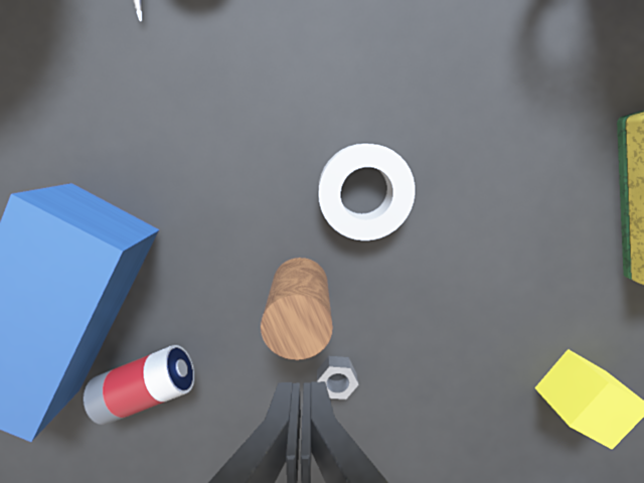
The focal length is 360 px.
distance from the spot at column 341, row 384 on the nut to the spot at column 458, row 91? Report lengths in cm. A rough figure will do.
21 cm.

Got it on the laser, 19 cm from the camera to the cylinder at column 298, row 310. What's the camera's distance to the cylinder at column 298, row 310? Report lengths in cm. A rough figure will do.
19 cm.

